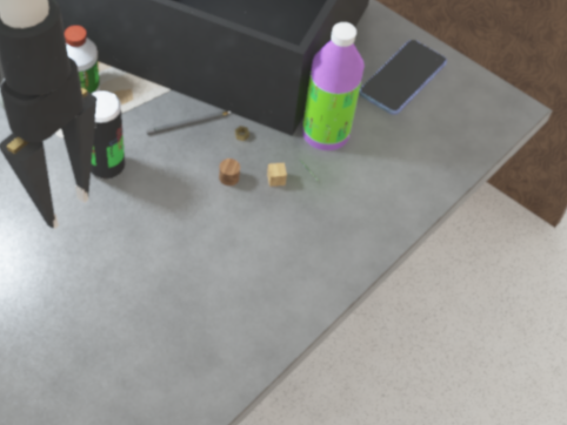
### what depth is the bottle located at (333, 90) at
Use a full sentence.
Relative to the camera, the bottle located at (333, 90) sits at a depth of 1.48 meters.

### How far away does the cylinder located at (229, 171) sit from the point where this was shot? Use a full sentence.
The cylinder located at (229, 171) sits 1.51 meters from the camera.

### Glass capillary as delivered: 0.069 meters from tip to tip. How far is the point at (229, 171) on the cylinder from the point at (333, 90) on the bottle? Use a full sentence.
Measured point to point, the point at (229, 171) on the cylinder and the point at (333, 90) on the bottle are 0.18 meters apart.

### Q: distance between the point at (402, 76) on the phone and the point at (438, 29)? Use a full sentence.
A straight line from the point at (402, 76) on the phone to the point at (438, 29) would be 0.59 meters long.

